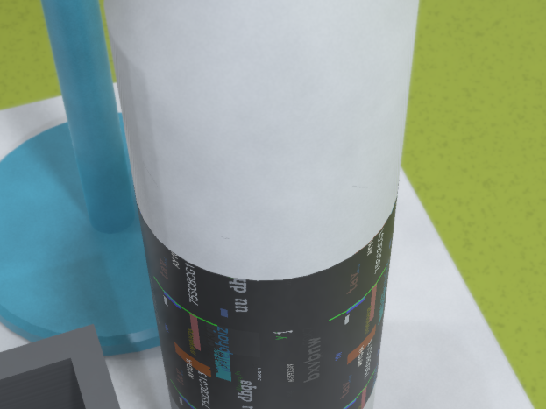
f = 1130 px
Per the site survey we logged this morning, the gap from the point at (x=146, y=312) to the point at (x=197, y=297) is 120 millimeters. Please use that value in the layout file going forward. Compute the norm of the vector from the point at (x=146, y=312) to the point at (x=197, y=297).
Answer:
120 millimeters.
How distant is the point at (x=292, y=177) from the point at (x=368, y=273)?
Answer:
58 millimeters.
